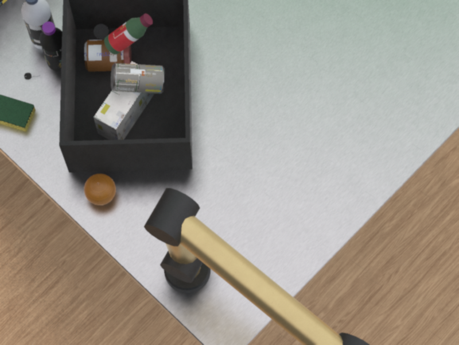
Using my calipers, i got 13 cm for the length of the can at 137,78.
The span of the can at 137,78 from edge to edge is 7 cm.
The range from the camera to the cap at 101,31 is 286 cm.
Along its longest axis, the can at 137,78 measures 13 cm.
